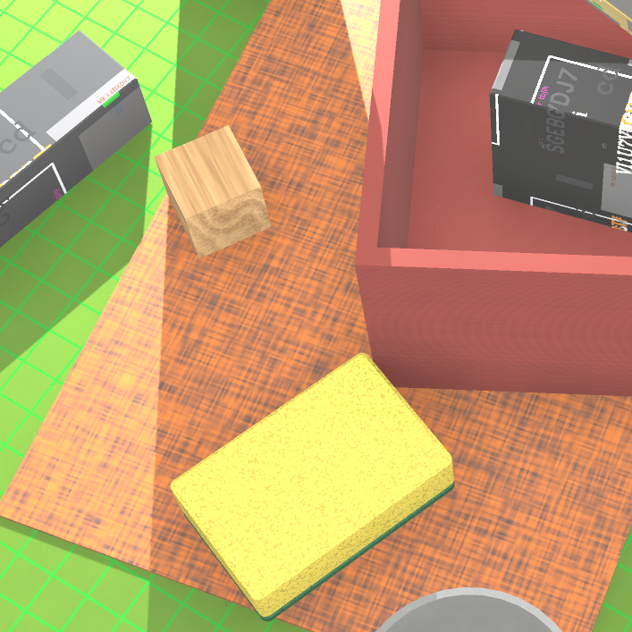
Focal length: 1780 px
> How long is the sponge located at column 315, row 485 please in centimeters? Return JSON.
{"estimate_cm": 10.8}
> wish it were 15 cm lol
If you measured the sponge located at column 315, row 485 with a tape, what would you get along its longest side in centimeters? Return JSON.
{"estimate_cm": 10.8}
